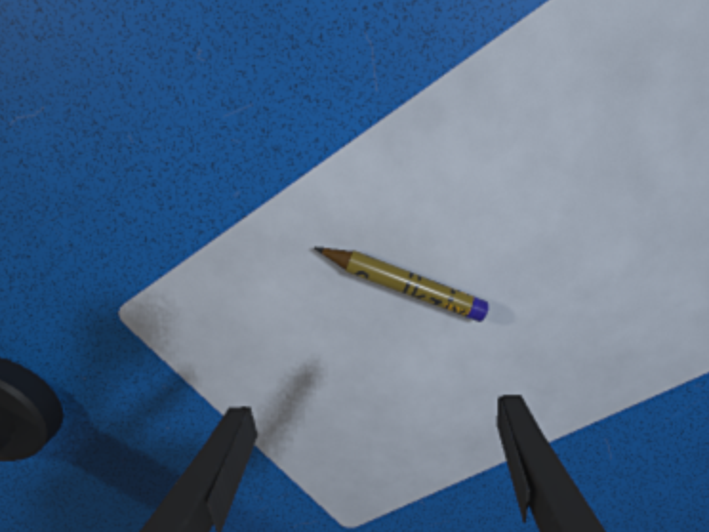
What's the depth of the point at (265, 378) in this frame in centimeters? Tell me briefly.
Approximately 34.8 centimetres.
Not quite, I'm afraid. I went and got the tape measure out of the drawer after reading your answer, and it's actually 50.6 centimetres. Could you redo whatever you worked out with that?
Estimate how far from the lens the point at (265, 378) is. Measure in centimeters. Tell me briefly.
No need to estimate: it's 50.6 centimetres.
